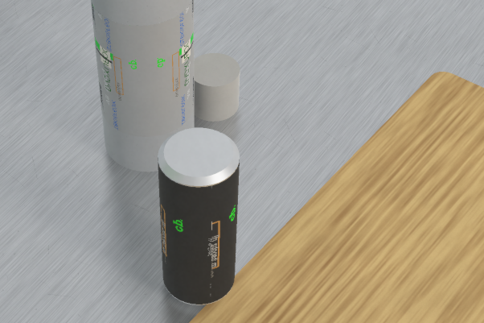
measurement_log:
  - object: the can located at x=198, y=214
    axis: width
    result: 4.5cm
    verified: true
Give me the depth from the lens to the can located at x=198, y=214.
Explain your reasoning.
Real size = 4.5 cm (your figure)
Opposite edges: (160, 216), (236, 216)
Apparent size = 236 - 160 = 76 px
Focal length ~ 1000 px
Distance = focal length * real size / apparent size = 1000 * 4.5 / 76 = 59.2 cm
